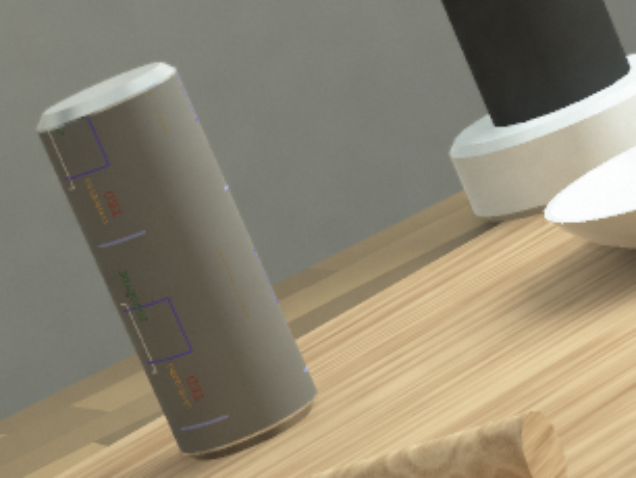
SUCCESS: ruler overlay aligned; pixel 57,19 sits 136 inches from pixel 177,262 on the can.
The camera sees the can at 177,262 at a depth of 44 inches.
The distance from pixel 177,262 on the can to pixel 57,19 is 136 inches.
